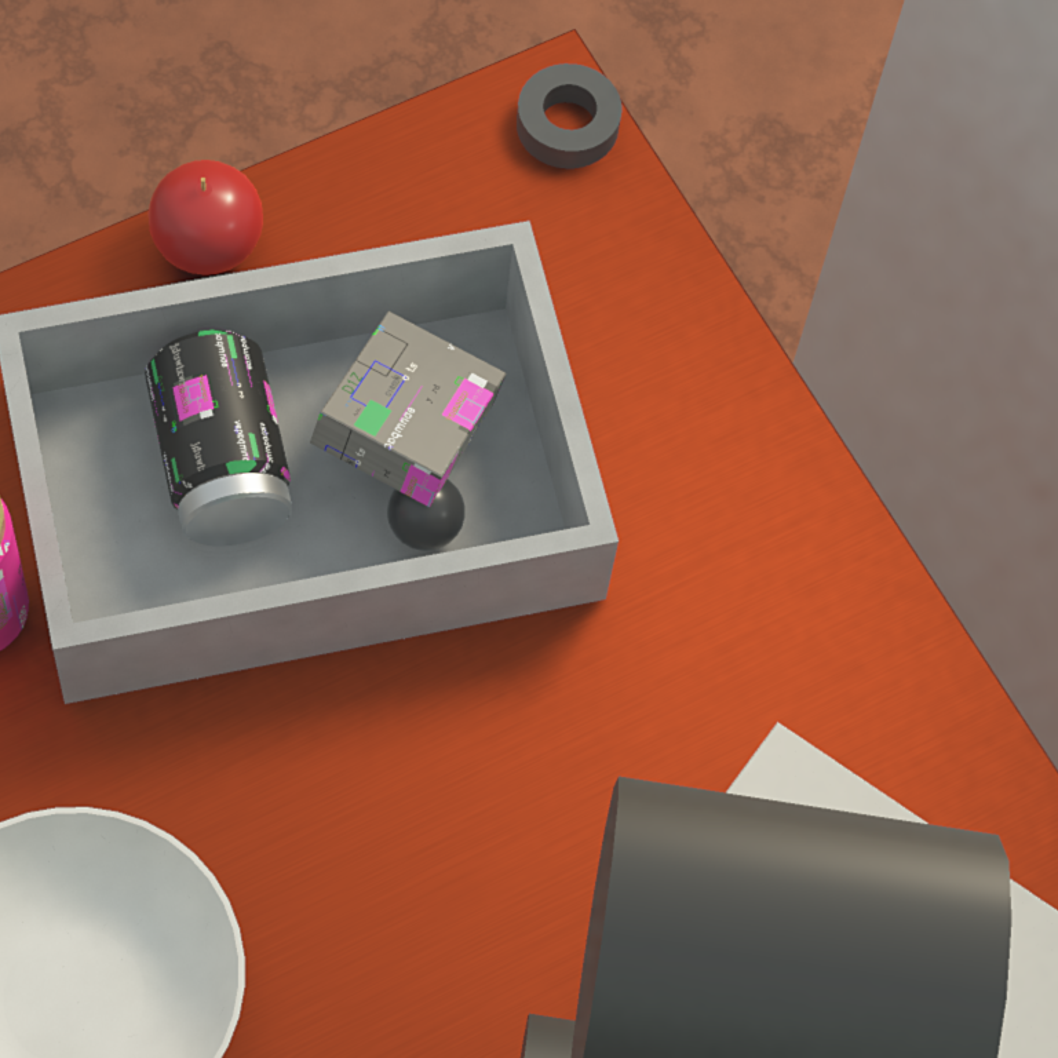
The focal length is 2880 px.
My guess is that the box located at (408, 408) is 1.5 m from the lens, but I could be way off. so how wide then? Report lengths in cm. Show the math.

Distance: about 154.9 cm
Edge pixels: (346, 375), (469, 440)
Apparent size = sqrt((469 - 346)^2 + (440 - 375)^2) = 139 px
True size = distance * apparent size / focal length = 154.9 * 139 / 2880 = 7.5 cm
